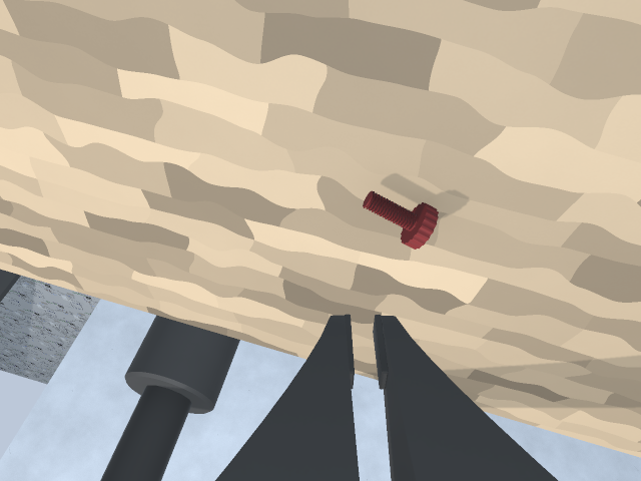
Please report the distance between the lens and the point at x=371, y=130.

Somewhere near 17.5 cm.

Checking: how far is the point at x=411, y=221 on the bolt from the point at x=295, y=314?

My estimate is 13.4 cm.

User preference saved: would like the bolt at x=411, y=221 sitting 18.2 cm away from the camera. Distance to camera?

19.1 cm, roughly.

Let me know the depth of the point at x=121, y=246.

The point at x=121, y=246 sits about 28.7 cm away.

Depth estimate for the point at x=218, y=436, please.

Roughly 60.8 cm.

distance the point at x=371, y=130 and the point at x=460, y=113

They're about 3.3 cm apart.

